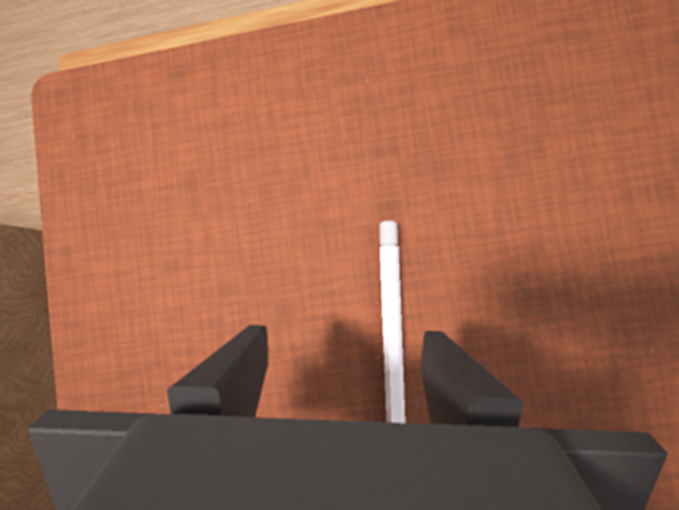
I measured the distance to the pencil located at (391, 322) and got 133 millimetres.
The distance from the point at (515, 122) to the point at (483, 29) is 39 millimetres.
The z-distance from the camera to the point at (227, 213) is 148 millimetres.
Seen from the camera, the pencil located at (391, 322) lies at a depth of 133 millimetres.
